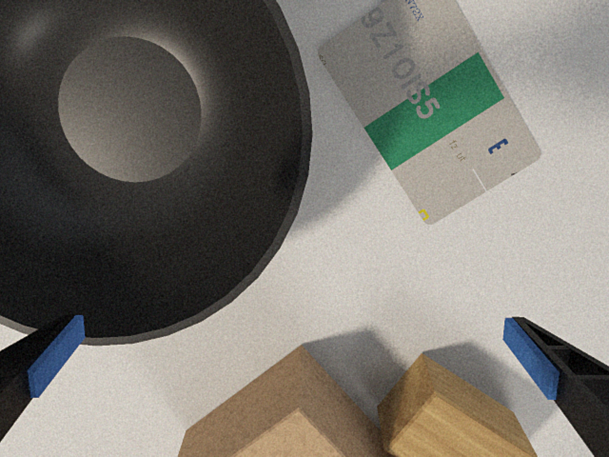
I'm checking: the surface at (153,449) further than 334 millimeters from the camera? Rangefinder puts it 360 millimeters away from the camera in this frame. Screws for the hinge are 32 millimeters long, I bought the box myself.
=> yes
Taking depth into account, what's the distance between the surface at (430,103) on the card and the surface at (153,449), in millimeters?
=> about 253 millimeters
